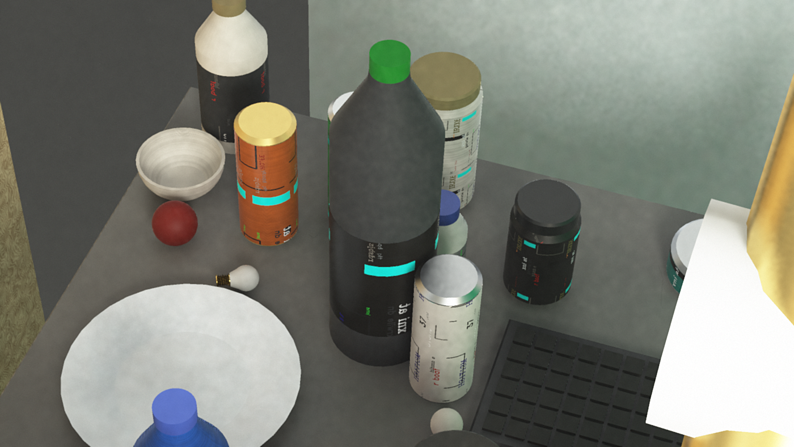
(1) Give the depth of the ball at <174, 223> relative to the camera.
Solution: 1.42 m
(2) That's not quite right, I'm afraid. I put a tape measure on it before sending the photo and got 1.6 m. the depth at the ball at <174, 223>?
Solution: 1.6 m
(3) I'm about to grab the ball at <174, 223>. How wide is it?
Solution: 0.04 m
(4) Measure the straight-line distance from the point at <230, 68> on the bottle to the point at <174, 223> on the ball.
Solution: 0.17 m
